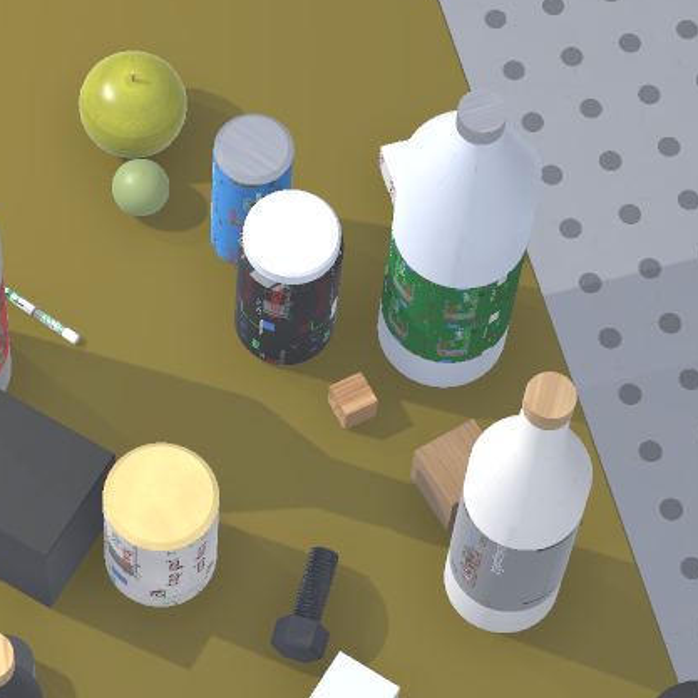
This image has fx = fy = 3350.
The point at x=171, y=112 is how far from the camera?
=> The camera is separated from the point at x=171, y=112 by 2.3 m.
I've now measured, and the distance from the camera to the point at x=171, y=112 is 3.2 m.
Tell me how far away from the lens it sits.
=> Along the camera's viewing axis, the point at x=171, y=112 is 3.2 m out.
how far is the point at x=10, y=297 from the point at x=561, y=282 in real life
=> In the real scene, the point at x=561, y=282 and the point at x=10, y=297 are separated by 1.17 m, point to point.
